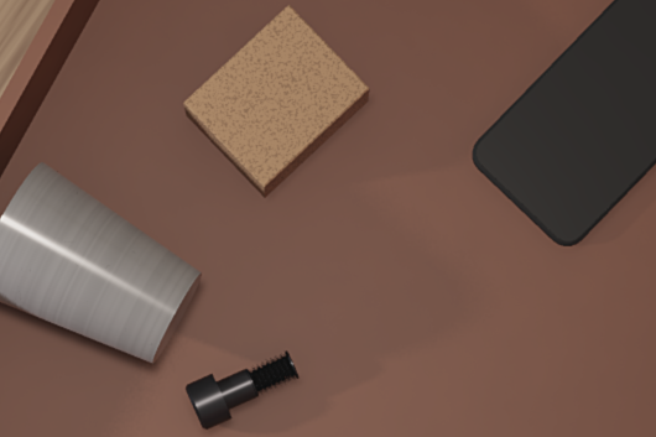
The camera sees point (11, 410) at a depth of 1.6 m.
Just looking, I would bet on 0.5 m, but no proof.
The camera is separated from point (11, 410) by 1.6 m.
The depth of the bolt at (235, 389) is 1.6 m.
